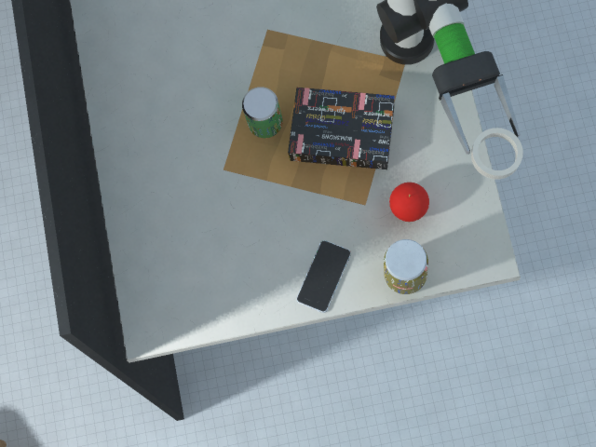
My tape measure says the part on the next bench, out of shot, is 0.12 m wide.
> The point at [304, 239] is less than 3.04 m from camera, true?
yes
